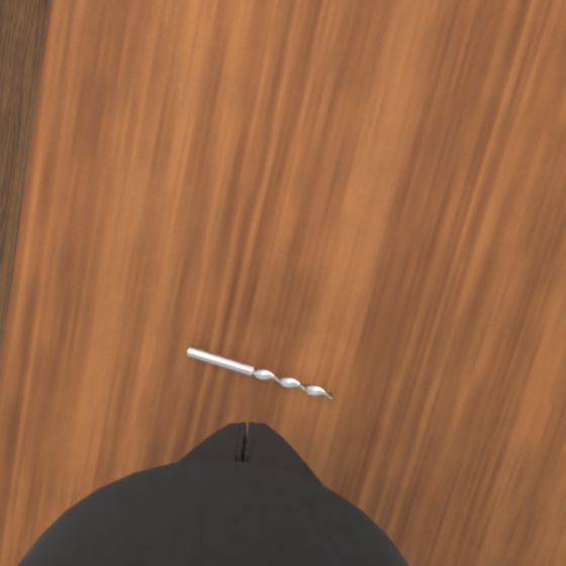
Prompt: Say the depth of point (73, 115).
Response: I'd estimate 6.9 inches.

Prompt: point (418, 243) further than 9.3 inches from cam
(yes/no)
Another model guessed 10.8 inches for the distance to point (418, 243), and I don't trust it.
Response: no

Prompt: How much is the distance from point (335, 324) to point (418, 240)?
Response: It comes to 2.1 inches.

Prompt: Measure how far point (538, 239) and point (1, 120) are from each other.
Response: 43.8 inches or so.

